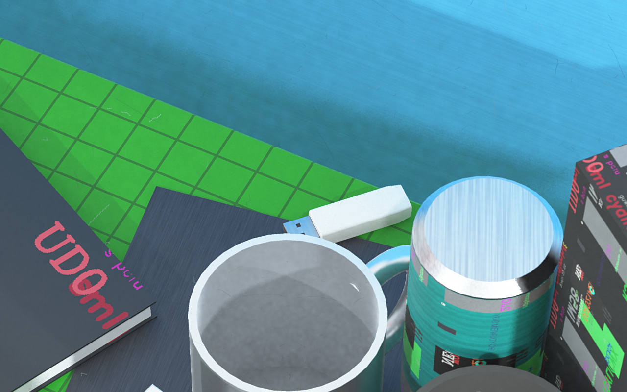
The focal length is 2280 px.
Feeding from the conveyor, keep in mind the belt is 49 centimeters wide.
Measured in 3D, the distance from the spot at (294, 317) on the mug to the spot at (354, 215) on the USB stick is 8 centimeters.
